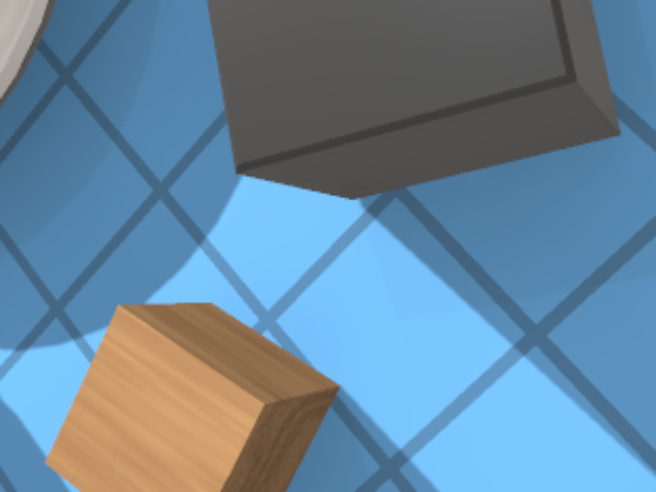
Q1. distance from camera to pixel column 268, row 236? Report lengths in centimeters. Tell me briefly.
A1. 16.8 centimeters, roughly.

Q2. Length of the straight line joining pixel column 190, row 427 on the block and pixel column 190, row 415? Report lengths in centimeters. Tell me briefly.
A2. Around 0.2 centimeters, point to point.

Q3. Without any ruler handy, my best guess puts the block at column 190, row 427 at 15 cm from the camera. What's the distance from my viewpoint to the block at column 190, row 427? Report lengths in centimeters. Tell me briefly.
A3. It's 14 centimeters away.

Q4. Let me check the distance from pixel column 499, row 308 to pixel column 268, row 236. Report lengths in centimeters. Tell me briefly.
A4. Roughly 4.2 centimeters in a straight line.

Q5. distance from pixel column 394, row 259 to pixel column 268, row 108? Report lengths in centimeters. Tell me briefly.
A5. roughly 4.7 centimeters

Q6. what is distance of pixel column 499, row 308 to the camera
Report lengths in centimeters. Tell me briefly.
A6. It's about 15.2 centimeters away.

